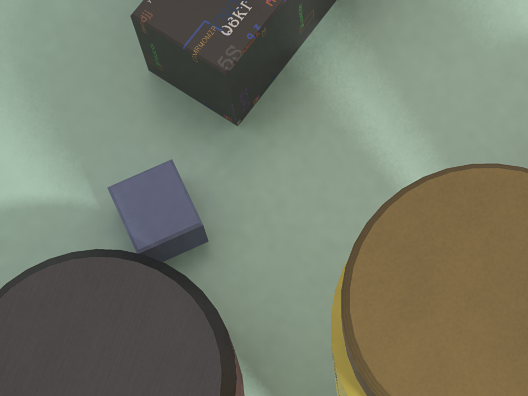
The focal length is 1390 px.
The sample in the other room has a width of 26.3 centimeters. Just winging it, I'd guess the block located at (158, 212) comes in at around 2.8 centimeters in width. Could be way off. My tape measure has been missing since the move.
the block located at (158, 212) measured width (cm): 2.2
